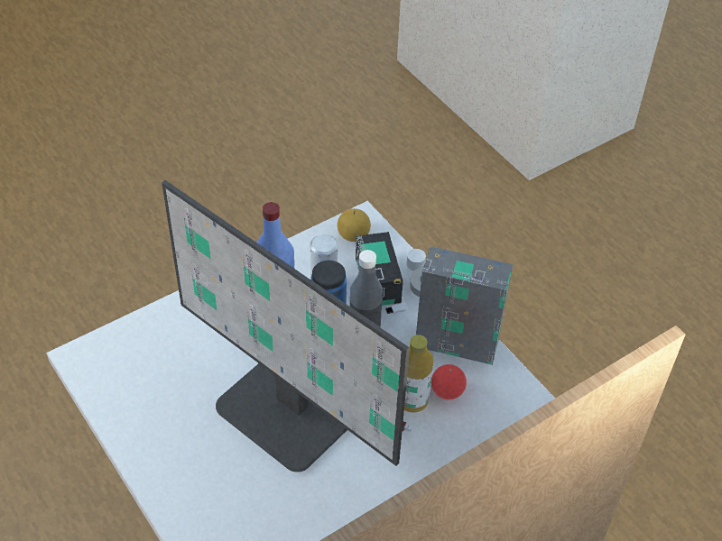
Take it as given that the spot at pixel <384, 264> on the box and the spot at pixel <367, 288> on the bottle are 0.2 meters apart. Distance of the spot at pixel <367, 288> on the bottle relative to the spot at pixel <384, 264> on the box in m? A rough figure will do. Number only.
0.2
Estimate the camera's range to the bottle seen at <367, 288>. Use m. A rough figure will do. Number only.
2.3
